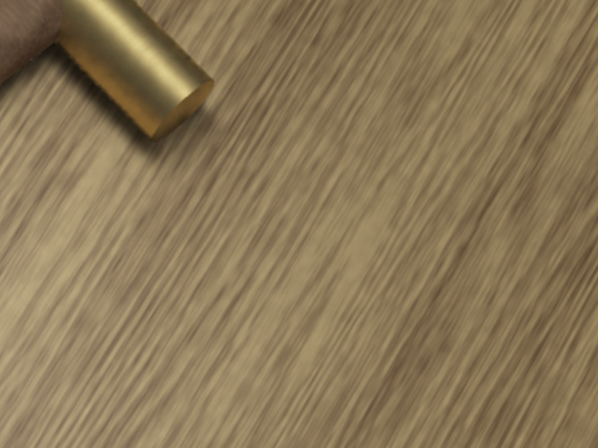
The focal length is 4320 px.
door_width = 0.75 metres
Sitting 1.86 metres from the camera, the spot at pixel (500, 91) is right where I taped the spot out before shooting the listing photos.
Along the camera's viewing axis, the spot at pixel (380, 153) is 1.83 metres out.
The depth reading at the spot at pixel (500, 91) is 1.86 metres.
